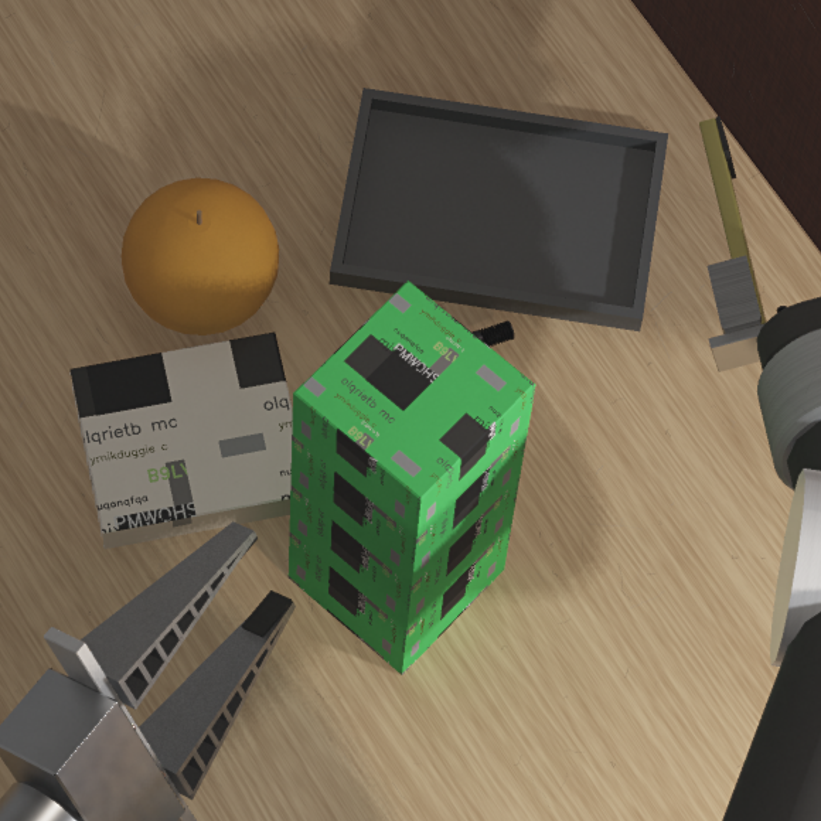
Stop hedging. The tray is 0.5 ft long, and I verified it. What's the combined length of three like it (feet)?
1.5 ft
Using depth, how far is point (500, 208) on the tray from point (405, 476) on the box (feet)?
1 ft
